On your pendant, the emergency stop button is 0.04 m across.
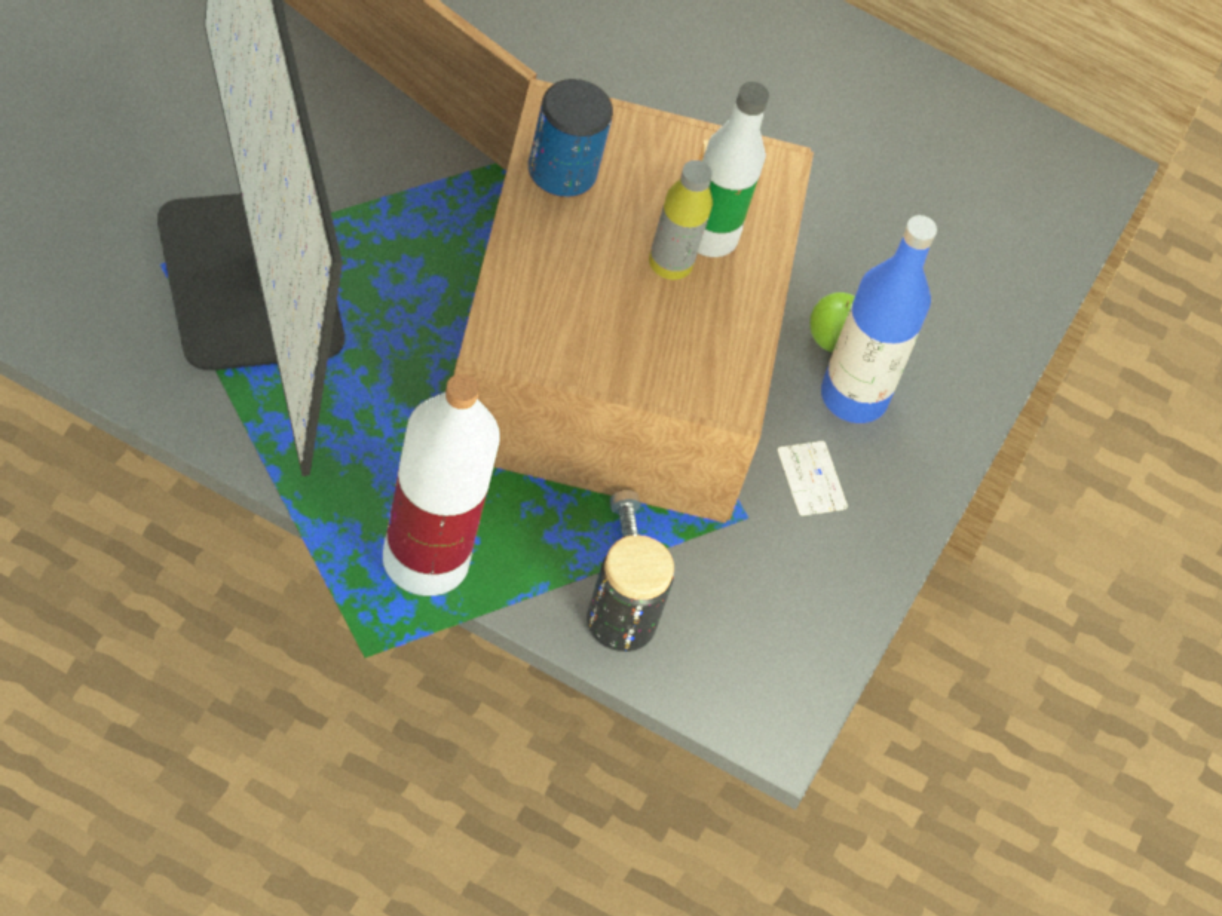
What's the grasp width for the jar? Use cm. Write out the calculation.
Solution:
Depth ≈ 313.0 cm
Opposite edges: (597, 582), (664, 604)
Apparent span = √((664 − 597)² + (604 − 582)²) = 71 px
Focal length ≈ 3170 px
True span = depth × apparent span / focal length = 313.0 × 71 / 3170 = 7.0 cm
